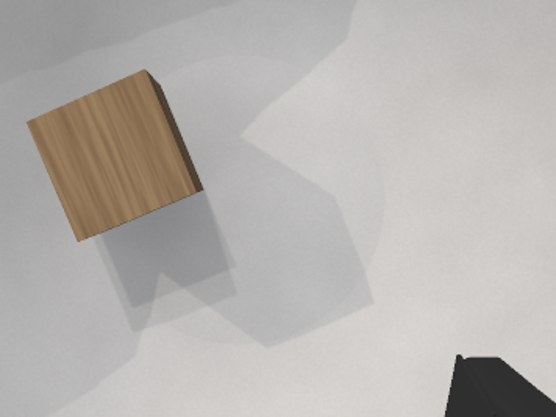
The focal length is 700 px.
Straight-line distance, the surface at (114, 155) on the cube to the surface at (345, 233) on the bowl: 6.8 centimeters.
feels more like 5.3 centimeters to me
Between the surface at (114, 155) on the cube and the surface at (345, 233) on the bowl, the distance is 6.8 centimeters.
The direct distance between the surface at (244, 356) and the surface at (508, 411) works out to 10 centimeters.
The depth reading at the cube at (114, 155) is 15.7 centimeters.
